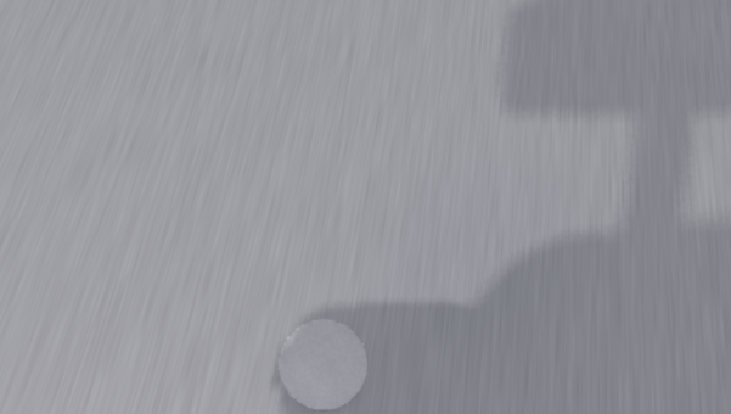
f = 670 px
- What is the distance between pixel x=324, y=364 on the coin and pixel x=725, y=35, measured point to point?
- 0.182m
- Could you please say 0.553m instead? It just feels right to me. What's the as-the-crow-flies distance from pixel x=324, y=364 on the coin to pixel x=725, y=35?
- 0.182m
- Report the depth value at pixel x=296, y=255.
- 0.199m
